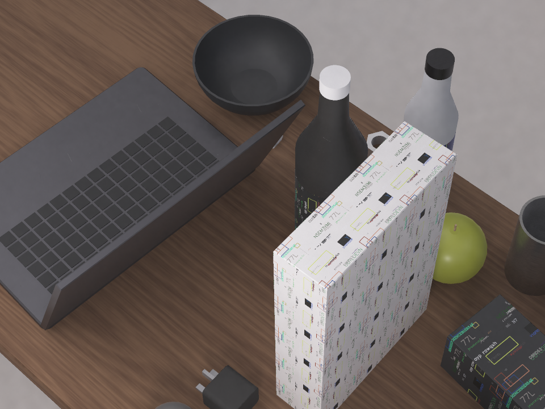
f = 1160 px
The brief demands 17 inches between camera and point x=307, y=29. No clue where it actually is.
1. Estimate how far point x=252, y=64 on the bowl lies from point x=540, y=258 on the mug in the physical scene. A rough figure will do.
19 inches
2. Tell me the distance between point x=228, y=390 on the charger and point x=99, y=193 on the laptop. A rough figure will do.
12 inches
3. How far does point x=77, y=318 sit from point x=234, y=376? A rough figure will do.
8 inches
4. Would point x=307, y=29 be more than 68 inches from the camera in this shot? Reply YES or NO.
YES
